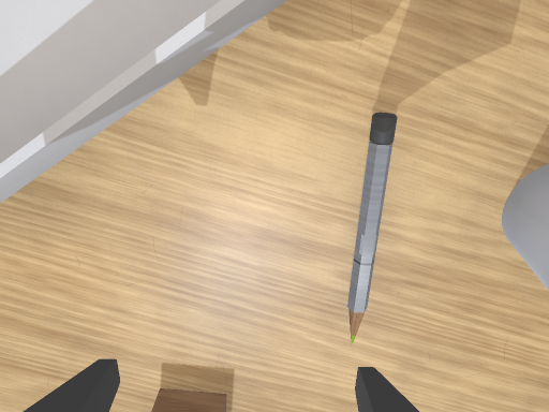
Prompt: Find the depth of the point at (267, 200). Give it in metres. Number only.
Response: 0.194

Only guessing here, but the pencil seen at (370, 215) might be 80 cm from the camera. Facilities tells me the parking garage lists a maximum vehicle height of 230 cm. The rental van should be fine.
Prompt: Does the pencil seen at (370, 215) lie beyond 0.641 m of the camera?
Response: no

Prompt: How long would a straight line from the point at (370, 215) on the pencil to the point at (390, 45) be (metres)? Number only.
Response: 0.076

